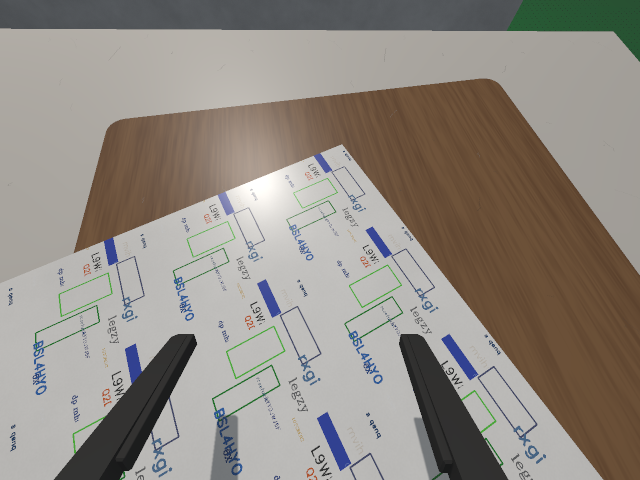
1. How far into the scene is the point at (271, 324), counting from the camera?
13.2 centimetres
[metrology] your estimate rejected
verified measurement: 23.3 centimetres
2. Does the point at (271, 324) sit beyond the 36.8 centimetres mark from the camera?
no
